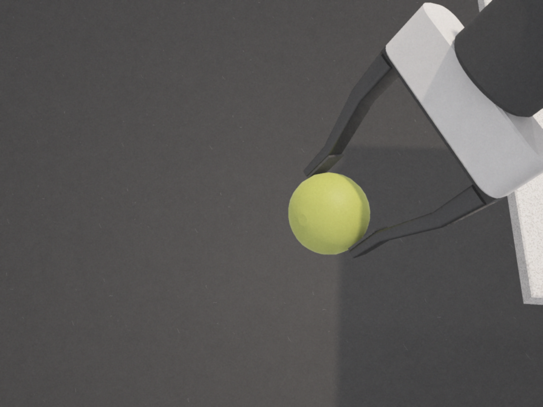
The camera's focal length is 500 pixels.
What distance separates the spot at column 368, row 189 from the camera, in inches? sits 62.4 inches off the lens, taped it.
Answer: Based on your figure, 62.4 inches.
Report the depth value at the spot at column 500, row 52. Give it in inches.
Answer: 10 inches from the camera.
